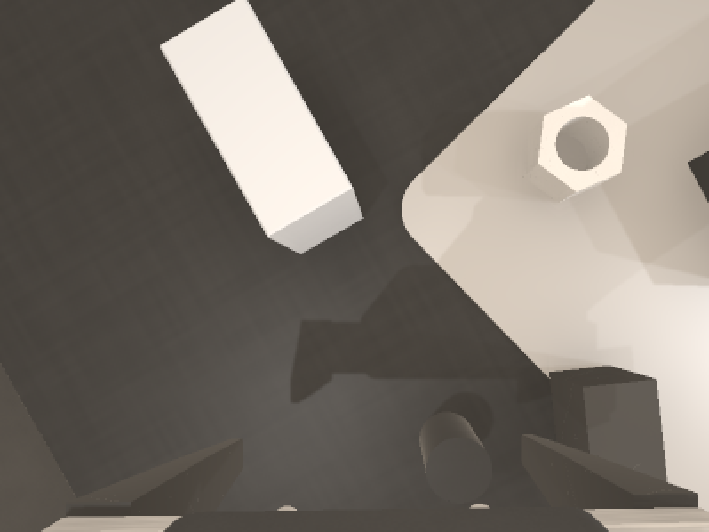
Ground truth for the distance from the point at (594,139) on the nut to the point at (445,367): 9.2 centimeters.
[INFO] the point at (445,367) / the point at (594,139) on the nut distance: 9.2 centimeters
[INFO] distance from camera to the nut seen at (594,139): 13.2 centimeters
